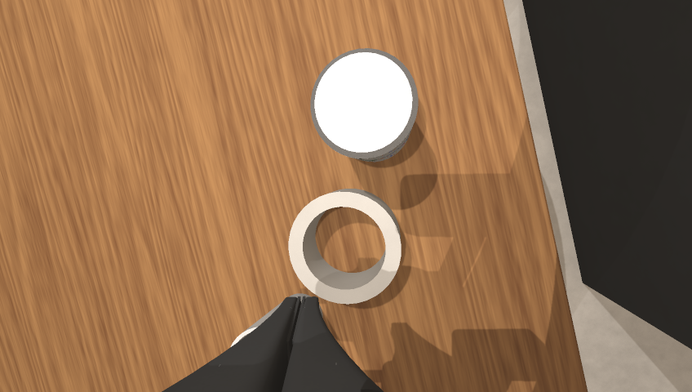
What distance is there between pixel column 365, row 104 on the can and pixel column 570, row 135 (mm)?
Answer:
836
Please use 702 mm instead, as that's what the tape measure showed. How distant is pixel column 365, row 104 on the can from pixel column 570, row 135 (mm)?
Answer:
702
